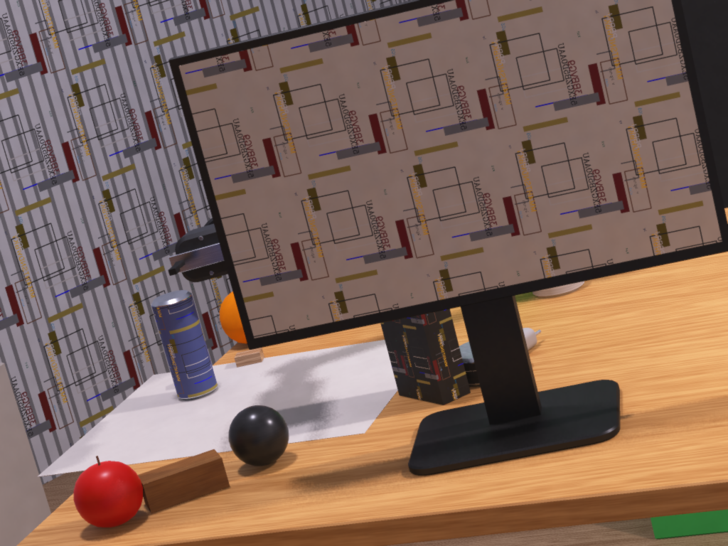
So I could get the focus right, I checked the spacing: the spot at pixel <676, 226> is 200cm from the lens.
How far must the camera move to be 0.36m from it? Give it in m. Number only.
1.64
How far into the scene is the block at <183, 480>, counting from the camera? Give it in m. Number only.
2.14
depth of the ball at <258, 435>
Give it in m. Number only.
2.16
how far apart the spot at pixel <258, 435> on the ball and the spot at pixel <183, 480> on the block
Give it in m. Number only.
0.1
